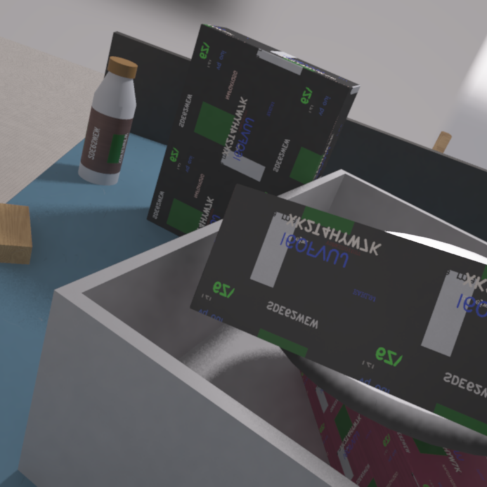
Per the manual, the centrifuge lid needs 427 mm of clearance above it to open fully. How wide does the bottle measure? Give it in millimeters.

Roughly 45 mm.

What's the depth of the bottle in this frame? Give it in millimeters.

Roughly 560 mm.

